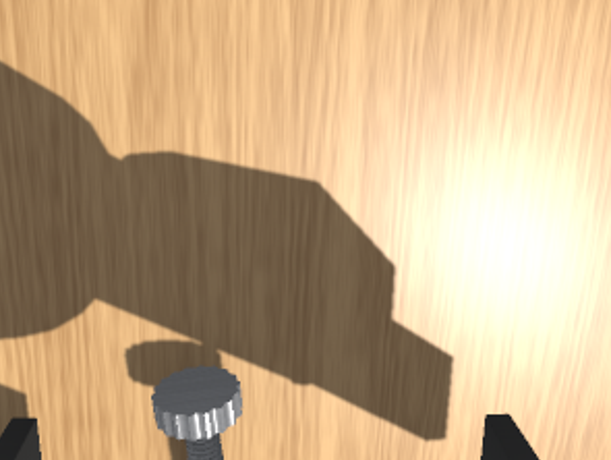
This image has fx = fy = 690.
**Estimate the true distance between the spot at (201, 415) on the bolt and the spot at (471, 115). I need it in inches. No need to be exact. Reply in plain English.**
The distance from the spot at (201, 415) on the bolt to the spot at (471, 115) is 3 inches.

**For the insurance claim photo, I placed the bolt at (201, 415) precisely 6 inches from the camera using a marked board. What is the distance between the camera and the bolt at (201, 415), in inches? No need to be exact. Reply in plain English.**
In camera coordinates, the bolt at (201, 415) has a depth of 6 inches.

